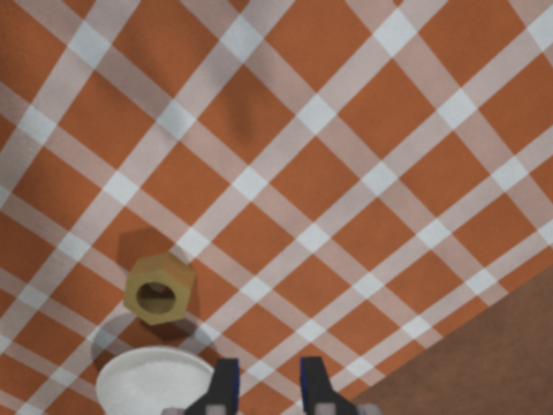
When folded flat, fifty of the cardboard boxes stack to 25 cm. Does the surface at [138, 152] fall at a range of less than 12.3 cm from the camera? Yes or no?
No.
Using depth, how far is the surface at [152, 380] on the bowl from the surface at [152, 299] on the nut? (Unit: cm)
The distance is about 8.3 cm.
